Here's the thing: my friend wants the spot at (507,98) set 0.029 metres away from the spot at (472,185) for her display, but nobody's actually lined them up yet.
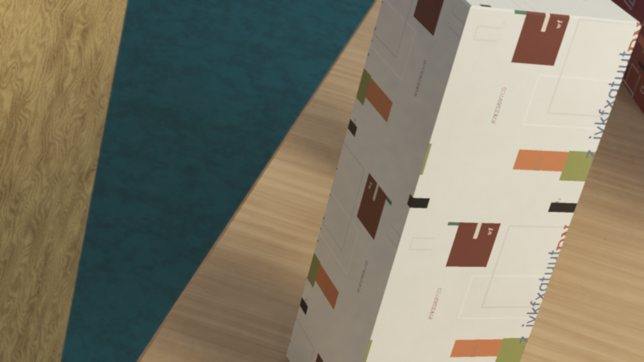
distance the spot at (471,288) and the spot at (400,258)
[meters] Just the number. 0.039
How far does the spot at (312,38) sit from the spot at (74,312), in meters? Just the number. 1.425
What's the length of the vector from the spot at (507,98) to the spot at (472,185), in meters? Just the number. 0.038
